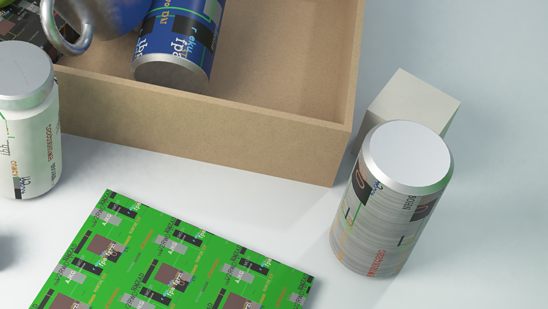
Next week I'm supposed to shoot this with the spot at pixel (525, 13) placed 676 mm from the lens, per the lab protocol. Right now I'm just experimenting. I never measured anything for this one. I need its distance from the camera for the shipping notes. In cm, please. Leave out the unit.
92

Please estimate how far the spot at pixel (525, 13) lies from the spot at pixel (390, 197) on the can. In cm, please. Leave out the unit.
39.8

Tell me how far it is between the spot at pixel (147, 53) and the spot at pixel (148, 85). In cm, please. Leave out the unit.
4.7

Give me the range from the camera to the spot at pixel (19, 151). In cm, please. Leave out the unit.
63.7

